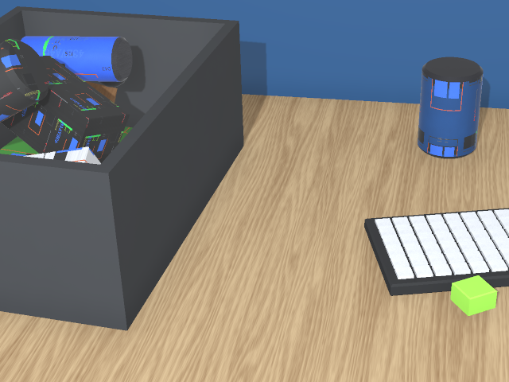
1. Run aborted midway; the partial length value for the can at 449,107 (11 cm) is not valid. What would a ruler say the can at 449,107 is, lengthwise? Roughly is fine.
Estimated 13 cm.
